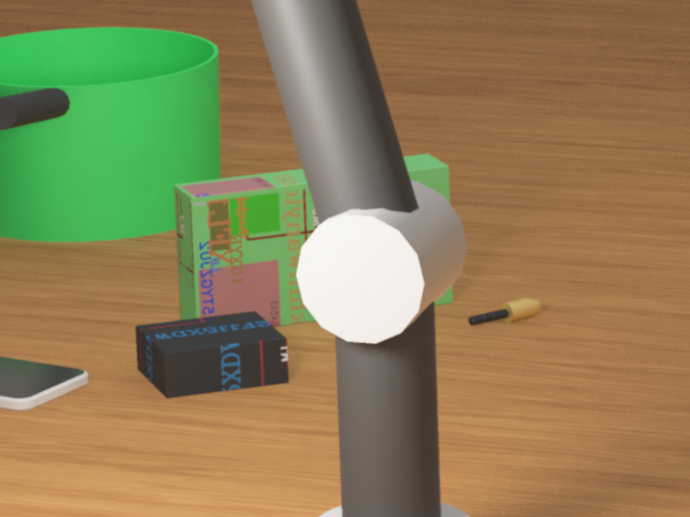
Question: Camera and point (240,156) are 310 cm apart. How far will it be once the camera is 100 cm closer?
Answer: 210 cm

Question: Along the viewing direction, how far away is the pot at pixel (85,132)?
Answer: 286 cm

